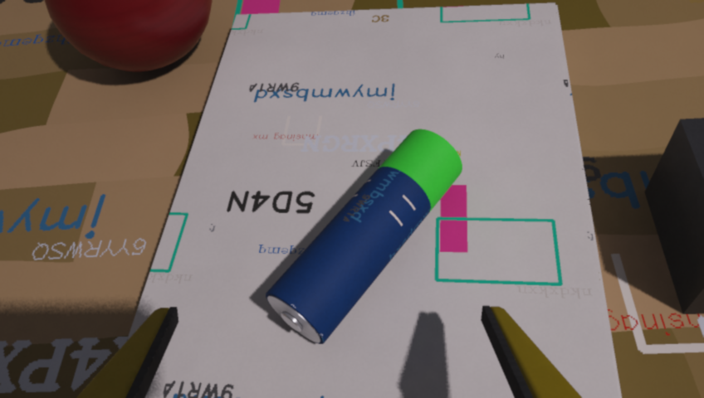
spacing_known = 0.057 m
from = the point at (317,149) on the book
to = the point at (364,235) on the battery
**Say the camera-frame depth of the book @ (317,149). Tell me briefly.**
0.208 m from the camera.

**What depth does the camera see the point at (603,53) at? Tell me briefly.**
The depth is 0.236 m.

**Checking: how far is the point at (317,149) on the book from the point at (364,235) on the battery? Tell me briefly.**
No need to estimate: it's 0.057 m.

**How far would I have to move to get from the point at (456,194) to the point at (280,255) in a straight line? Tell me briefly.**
I get 0.06 m.

